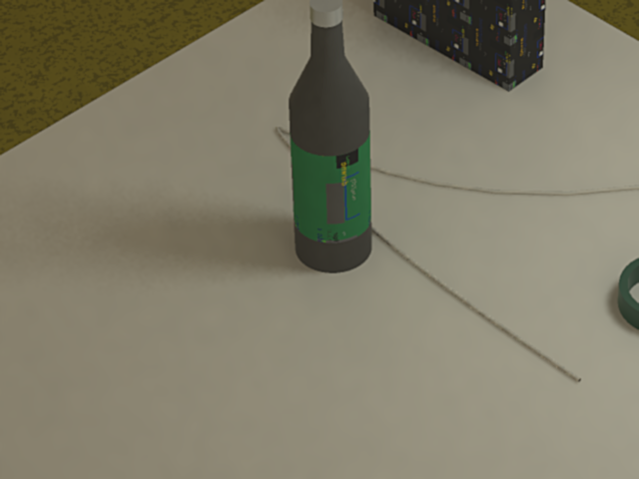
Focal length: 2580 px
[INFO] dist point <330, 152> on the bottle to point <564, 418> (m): 0.33
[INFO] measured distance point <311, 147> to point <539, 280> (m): 0.27
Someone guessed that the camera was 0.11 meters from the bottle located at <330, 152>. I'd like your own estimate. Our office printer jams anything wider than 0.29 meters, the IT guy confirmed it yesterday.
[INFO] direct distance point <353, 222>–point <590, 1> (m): 1.98
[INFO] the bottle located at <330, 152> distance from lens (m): 2.41
